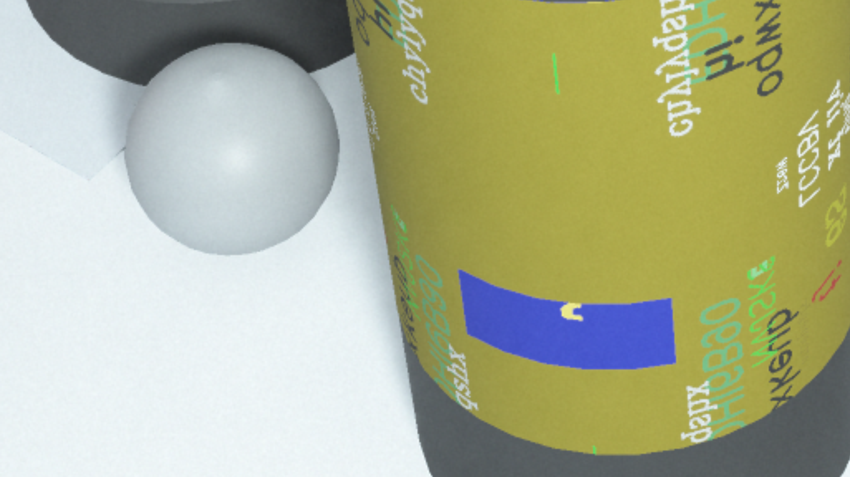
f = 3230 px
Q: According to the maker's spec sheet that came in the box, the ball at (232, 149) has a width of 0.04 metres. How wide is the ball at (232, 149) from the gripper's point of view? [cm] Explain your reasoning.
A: Physical size = 4.0 cm (as stated)
Answer: 4.0 cm
